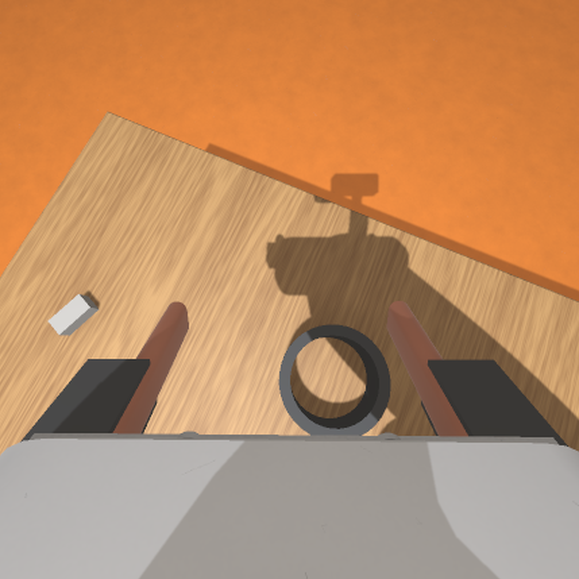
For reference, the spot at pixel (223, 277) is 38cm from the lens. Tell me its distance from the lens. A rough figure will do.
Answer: 38cm
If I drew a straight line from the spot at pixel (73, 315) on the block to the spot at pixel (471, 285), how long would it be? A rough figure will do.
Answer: Around 41cm
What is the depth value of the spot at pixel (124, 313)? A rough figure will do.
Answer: Around 37cm
